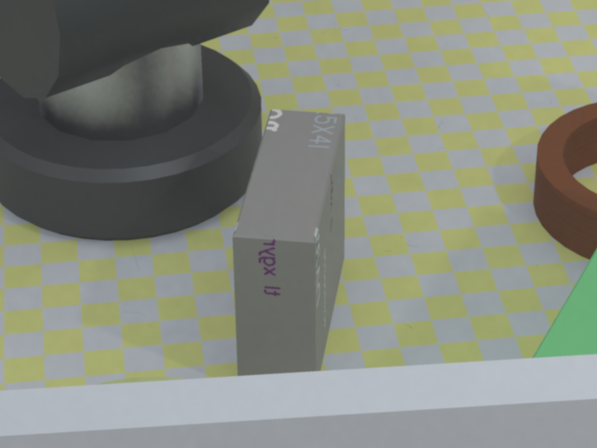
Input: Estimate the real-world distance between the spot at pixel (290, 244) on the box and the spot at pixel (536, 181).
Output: 16.4 cm
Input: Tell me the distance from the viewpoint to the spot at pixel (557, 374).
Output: 33.8 cm
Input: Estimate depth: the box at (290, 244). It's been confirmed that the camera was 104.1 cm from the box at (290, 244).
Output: 104.1 cm
